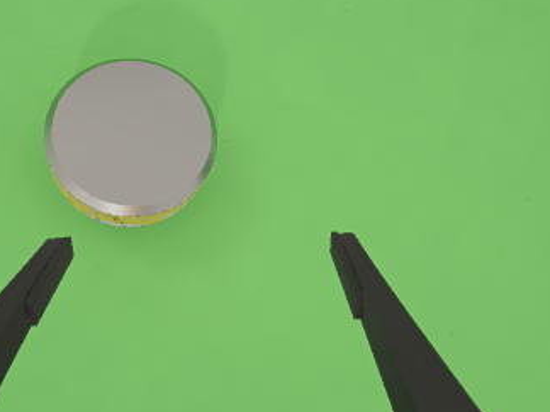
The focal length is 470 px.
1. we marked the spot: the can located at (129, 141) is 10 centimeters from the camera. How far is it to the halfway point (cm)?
5
